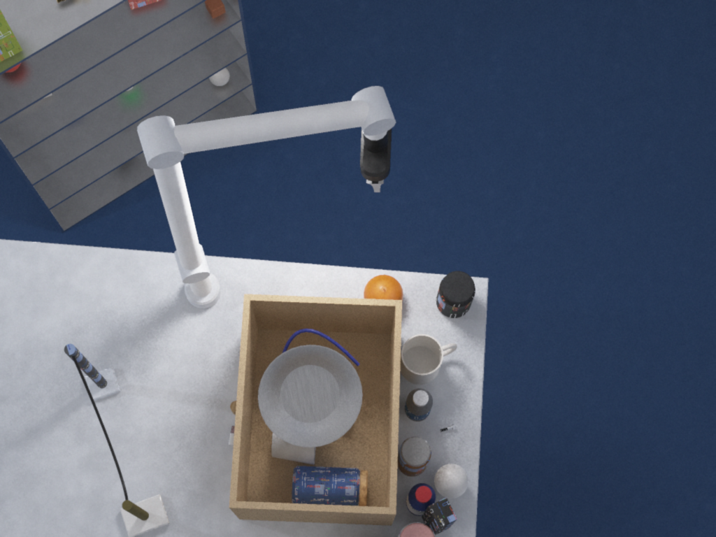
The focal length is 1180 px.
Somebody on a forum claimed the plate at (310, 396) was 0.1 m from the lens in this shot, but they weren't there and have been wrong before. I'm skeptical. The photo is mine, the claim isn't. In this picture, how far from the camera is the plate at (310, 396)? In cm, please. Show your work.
True size: about 19.6 cm
Edges: (258, 396), (361, 396)
Size in pixels = 361 - 258 = 103 px
Distance from the camera = focal length * true size / size in pixels = 1180 * 19.6 / 103 = 224.5 cm
